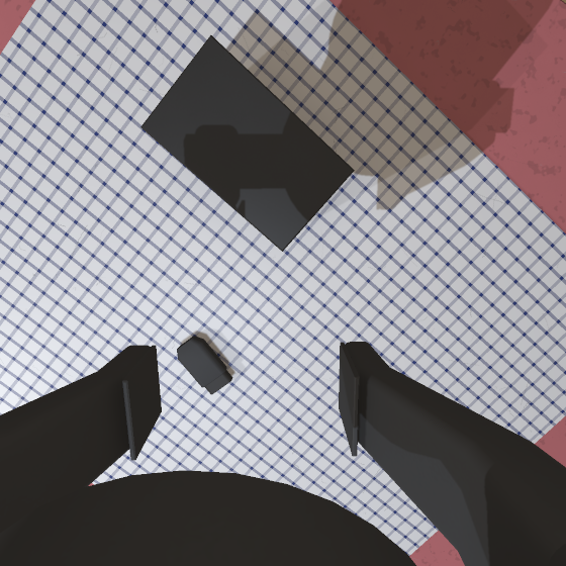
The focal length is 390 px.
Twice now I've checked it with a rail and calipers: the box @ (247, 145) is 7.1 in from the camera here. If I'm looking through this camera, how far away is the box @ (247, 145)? 7.1 in
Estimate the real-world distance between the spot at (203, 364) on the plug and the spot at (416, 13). 10.1 in
